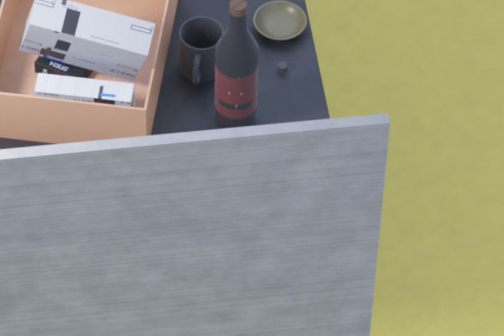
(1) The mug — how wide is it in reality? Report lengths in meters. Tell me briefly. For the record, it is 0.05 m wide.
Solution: According to the information above, 0.05 m.
